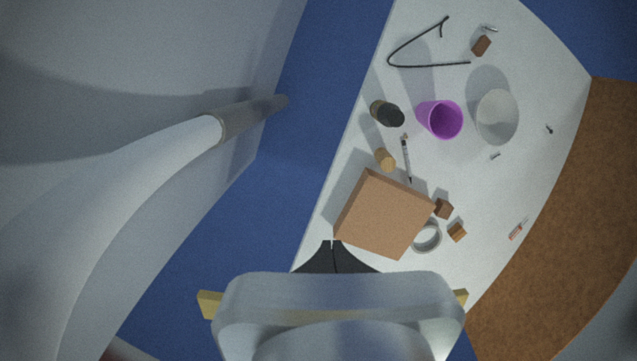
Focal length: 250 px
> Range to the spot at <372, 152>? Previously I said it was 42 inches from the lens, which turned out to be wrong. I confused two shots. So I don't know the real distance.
21.7 inches.
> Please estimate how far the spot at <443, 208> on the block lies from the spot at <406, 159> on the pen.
6.1 inches.
